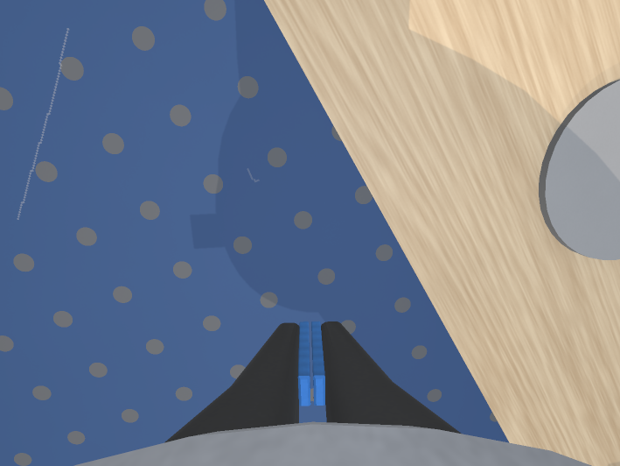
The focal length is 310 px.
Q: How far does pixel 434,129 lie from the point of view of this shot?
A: 13.9 cm or so.
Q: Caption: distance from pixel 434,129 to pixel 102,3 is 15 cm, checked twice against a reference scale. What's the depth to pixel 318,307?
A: That's 16.6 cm.
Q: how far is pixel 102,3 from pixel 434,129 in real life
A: It comes to 15 cm.
